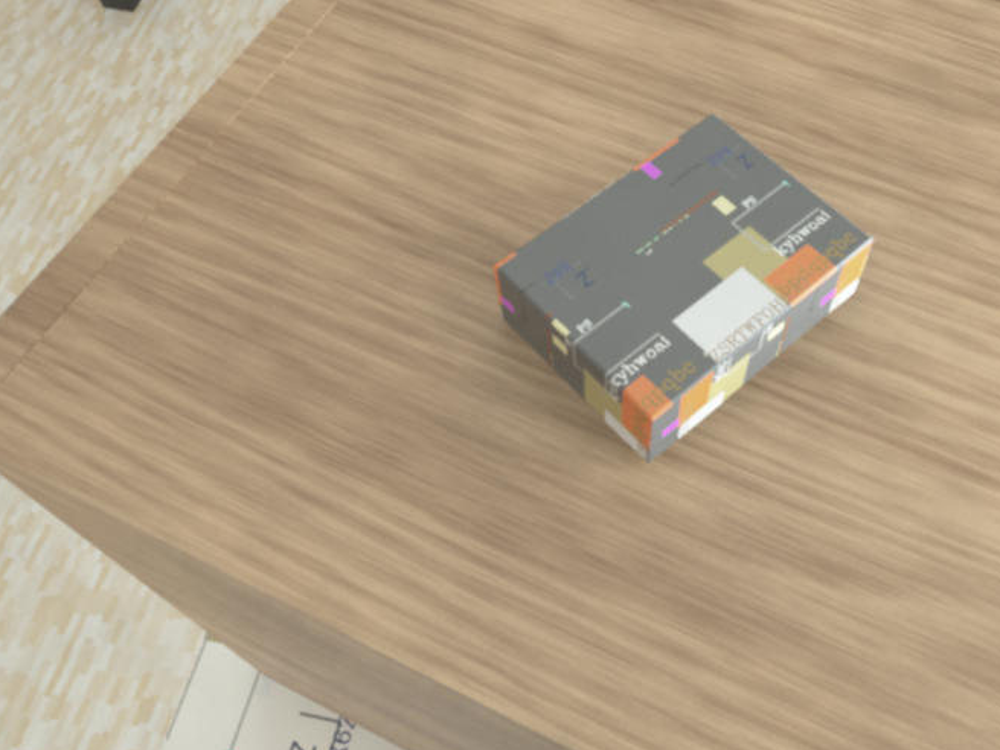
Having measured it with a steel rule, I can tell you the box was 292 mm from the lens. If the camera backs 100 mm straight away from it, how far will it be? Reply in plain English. That would be 392 mm.
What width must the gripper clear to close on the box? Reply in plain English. Edge to edge, the box spans 95 mm.
